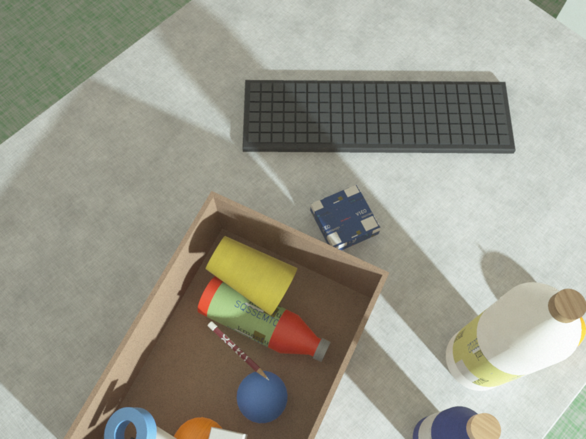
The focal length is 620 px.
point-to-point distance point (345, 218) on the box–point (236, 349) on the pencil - 10 in
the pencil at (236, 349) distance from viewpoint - 31.7 in
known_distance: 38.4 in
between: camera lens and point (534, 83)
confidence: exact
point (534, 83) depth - 38.4 in
